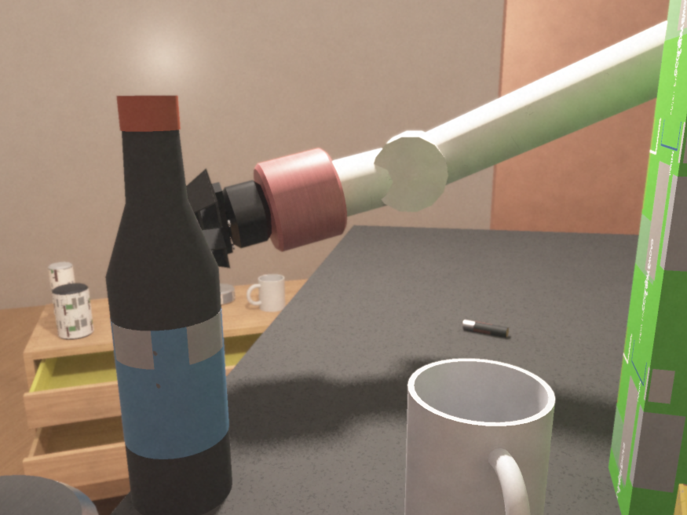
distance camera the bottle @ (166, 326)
Approximately 308 mm.

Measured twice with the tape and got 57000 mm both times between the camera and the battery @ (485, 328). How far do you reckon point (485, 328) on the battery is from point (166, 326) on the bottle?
roughly 372 mm

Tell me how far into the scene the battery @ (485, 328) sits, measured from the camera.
That 57000 mm doesn't fit this picture. I'd estimate 598 mm.

